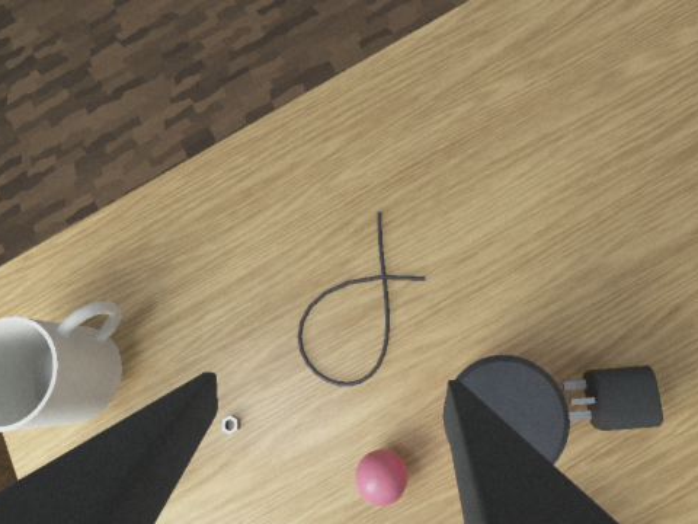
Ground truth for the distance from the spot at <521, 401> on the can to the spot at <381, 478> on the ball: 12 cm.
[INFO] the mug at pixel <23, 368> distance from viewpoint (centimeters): 45.4
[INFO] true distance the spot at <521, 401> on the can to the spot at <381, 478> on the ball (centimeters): 12
